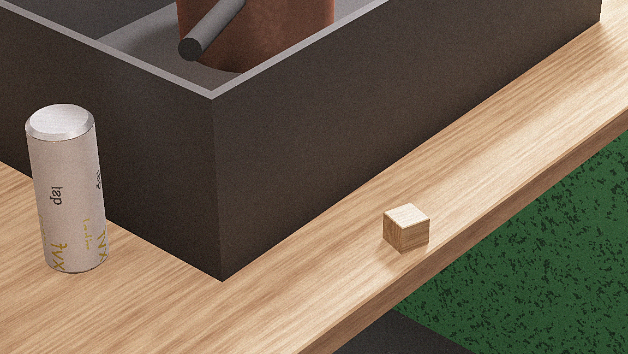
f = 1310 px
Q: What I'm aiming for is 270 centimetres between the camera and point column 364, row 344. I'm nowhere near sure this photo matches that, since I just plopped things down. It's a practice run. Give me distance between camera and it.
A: 209.8 centimetres
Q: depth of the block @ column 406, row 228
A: 106.9 centimetres
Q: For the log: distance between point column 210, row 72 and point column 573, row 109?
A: 36.6 centimetres
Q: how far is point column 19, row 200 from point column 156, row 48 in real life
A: 29.4 centimetres
